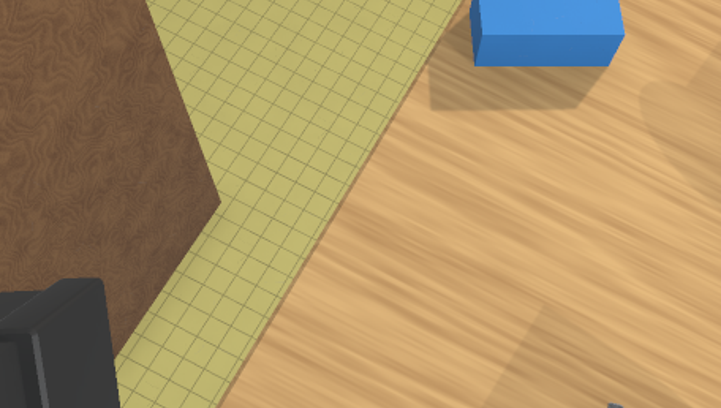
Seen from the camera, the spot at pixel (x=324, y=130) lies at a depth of 127.2 cm.
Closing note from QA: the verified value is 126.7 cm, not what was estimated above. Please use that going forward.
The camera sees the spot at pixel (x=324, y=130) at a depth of 126.7 cm.
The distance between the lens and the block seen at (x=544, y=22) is 33.6 cm.
